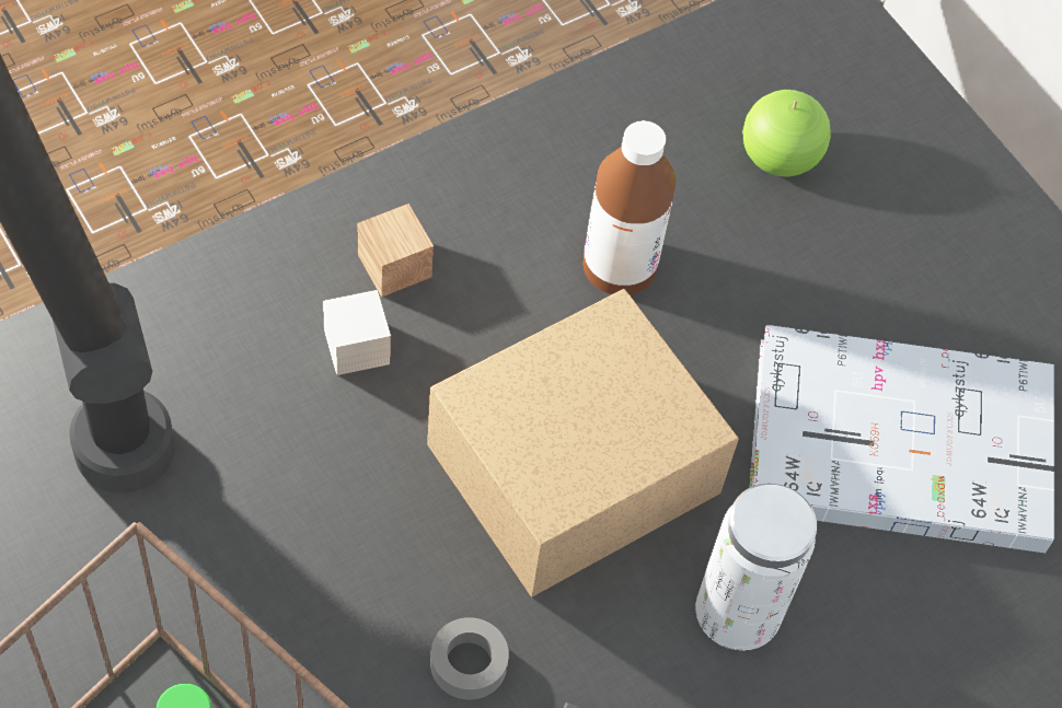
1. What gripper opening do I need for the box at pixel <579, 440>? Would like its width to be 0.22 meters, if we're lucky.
I'd estimate 0.19 meters.
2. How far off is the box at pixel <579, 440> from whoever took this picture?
The box at pixel <579, 440> sits about 1.44 meters away.
